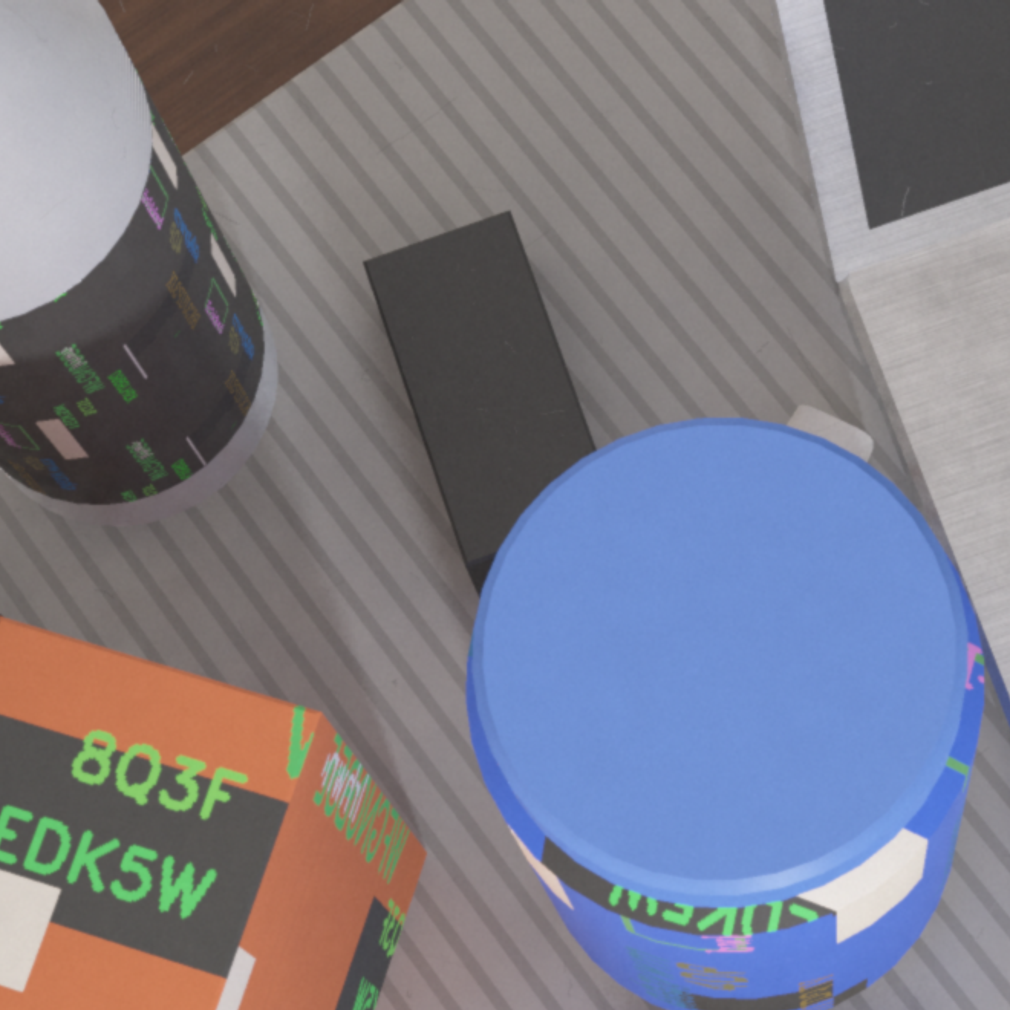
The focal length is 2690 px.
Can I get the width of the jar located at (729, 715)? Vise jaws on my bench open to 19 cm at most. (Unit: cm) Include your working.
Distance from the camera ≈ 43.5 cm
Edges: (517, 842), (963, 586)
Apparent size = √((963 − 517)² + (842 − 586)²) = 514 px
Physical size = distance from the camera × apparent size ÷ focal length = 43.5 × 514 ÷ 2690 = 8.3 cm
